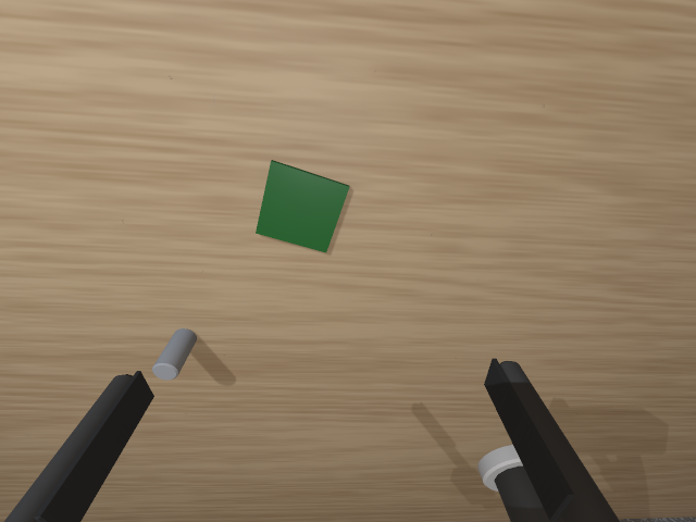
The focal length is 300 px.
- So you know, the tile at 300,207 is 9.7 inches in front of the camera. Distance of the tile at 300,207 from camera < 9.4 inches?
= no
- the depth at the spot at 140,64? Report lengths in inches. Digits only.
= 7.8
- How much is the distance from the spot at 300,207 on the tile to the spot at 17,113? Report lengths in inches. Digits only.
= 7.9
